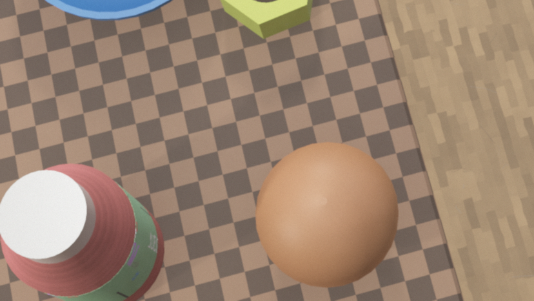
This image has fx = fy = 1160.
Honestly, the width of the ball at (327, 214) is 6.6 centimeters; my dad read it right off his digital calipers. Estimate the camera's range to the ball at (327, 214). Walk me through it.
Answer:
Physical size = 6.6 cm, as given
Opposite edges: (276, 265), (378, 163)
Apparent size = √((378 - 276)² + (265 - 163)²) = 144 px
Distance = focal length × physical size / apparent size = 1160 × 6.6 / 144 = 53.2 cm
